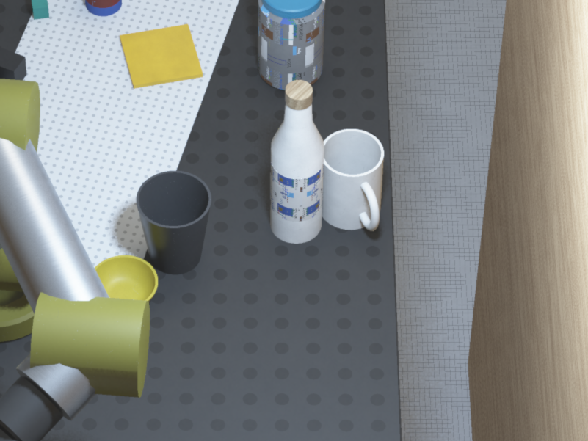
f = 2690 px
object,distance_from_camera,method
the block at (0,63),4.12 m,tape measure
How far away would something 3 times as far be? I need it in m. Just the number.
12.36
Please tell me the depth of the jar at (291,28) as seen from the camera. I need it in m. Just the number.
4.03
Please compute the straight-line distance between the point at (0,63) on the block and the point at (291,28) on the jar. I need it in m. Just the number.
0.46
